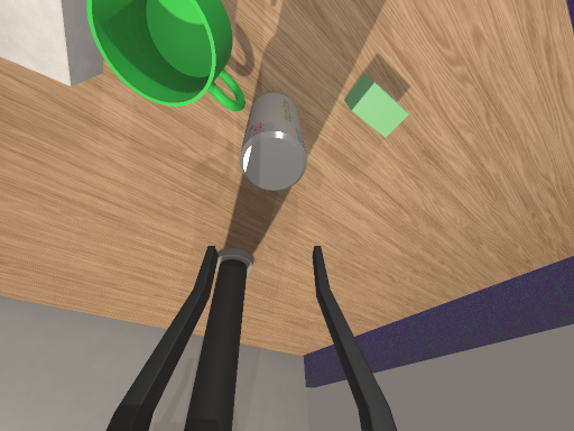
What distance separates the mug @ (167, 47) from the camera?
24.5 cm.

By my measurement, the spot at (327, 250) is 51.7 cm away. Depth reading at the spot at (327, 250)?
51.7 cm.

